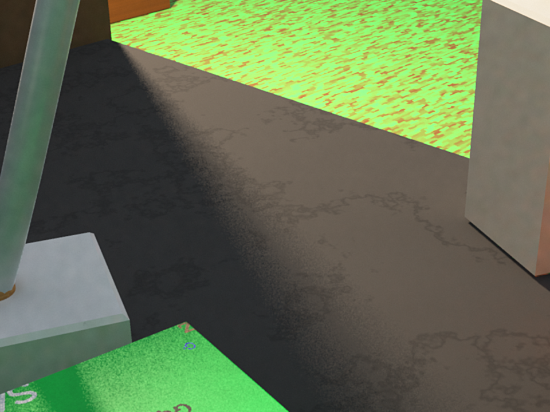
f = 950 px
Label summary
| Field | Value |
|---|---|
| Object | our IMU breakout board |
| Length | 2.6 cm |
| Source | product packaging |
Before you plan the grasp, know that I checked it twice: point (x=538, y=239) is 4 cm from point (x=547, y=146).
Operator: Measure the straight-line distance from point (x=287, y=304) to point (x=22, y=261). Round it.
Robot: 10 cm
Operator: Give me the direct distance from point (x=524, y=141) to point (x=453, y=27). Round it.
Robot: 244 cm
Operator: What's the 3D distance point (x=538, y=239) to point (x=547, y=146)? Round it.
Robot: 4 cm
